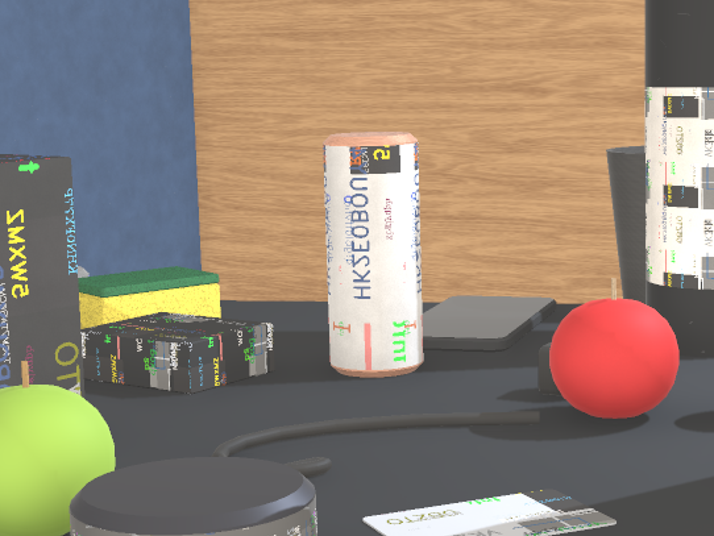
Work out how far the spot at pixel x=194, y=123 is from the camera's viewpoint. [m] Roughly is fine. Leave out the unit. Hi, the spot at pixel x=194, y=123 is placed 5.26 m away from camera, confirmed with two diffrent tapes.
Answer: 5.26
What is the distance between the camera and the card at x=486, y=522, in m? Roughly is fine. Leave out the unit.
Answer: 0.72
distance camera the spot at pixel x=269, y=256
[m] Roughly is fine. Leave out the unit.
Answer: 5.17
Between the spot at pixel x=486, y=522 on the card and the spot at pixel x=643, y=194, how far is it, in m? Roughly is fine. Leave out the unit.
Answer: 0.52
